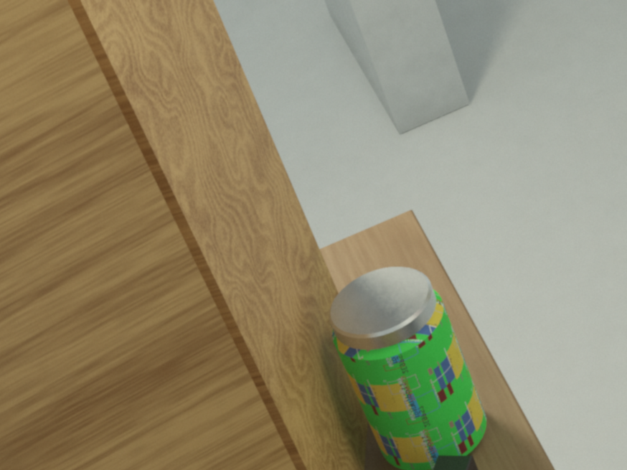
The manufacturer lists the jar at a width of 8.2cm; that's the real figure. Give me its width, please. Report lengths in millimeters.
82
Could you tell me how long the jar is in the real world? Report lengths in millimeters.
148
